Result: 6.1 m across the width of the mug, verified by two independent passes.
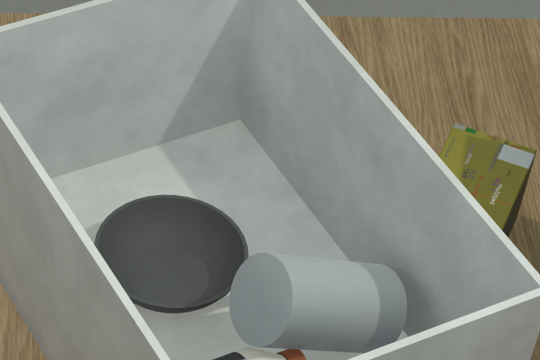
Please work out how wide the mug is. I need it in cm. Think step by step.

6.1 m can't be right, so I'll go by the picture.
Distance from the camera: about 130.7 cm
Endpoints: (315, 350), (321, 258)
Span in pixels = sqrt((321 - 315)^2 + (350 - 258)^2) = 92 px
Focal length: about 1860 px
Actual span = distance from the camera * span in pixels / focal length = 130.7 * 92 / 1860 = 6.5 cm
